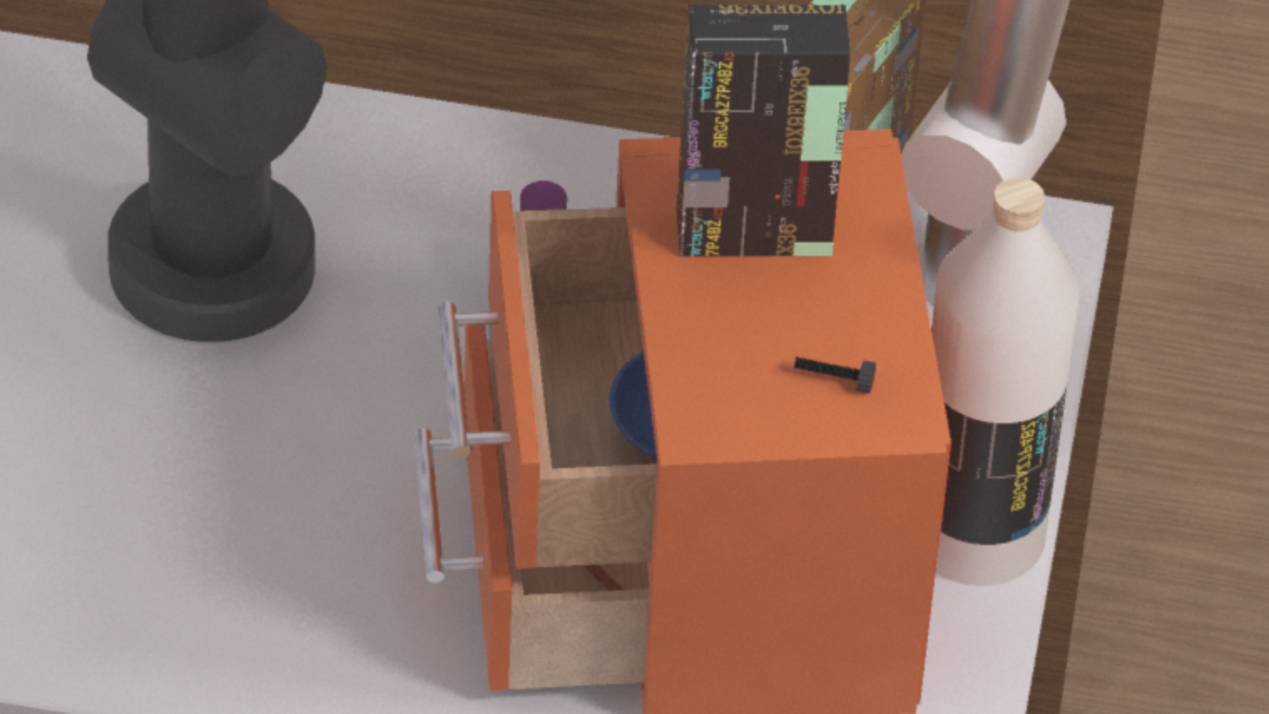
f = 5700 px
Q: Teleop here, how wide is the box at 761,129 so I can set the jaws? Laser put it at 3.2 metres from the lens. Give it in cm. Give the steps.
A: Distance = 320.0 cm (as stated)
Endpoints: (683, 126), (841, 136)
Apparent span = sqrt((841 - 683)^2 + (136 - 126)^2) = 158 px
Actual span = distance * apparent span / focal length = 320.0 * 158 / 5700 = 8.9 cm
